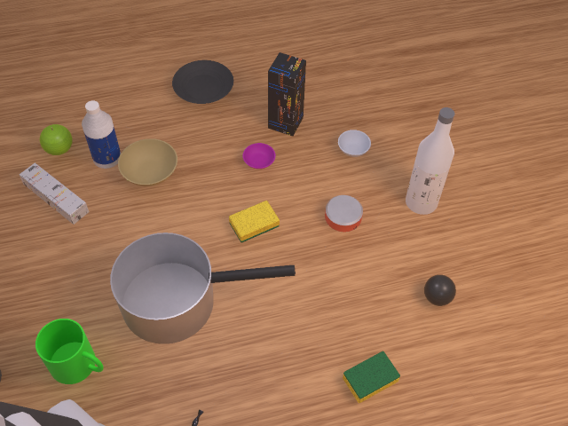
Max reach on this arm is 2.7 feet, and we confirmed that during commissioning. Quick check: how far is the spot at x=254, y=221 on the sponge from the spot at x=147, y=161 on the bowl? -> 1.1 feet
